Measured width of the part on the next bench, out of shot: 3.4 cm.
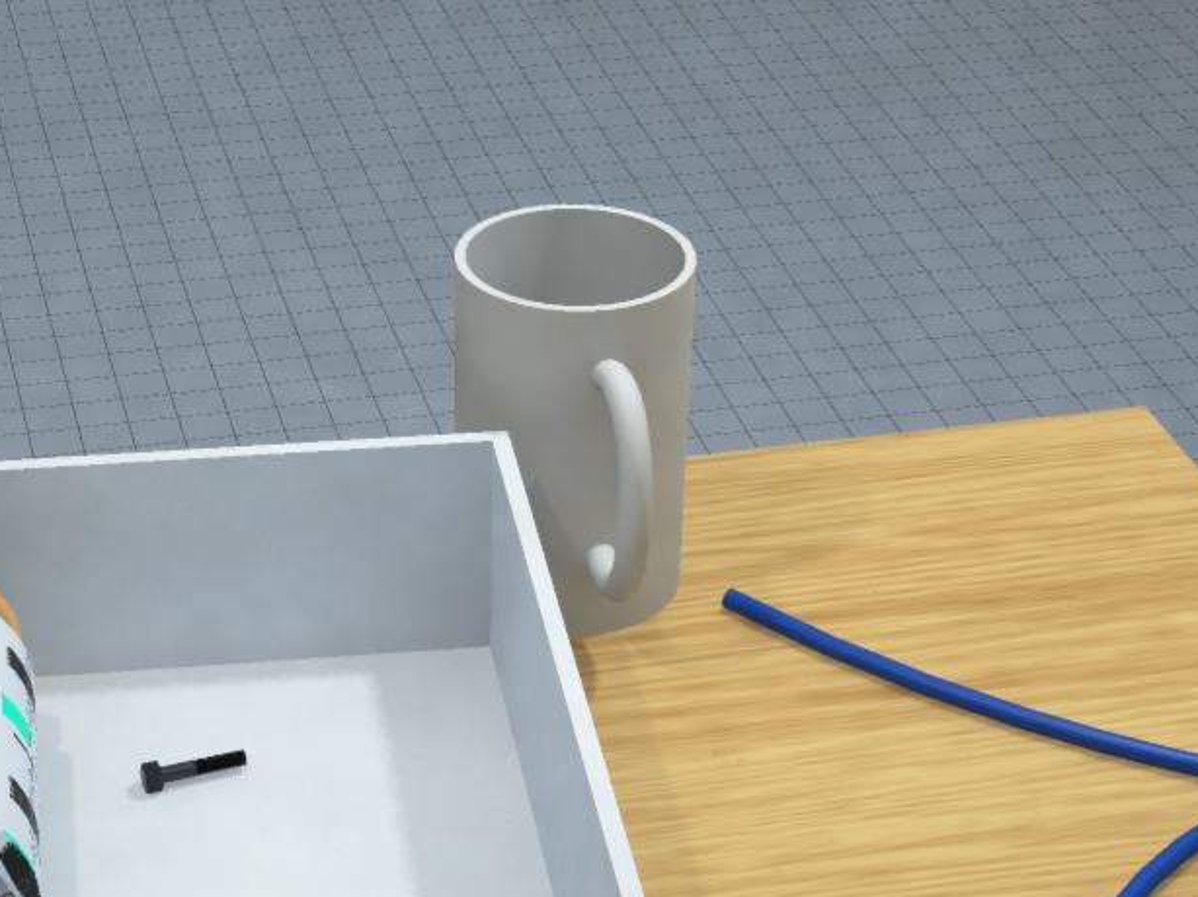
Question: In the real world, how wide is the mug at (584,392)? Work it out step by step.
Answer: Depth ≈ 92.9 cm
Endpoints: (455, 420), (687, 420)
Size in pixels = 687 - 455 = 232 px
Focal length ≈ 3080 px
Real size = depth × size in pixels / focal length = 92.9 × 232 / 3080 = 7.0 cm
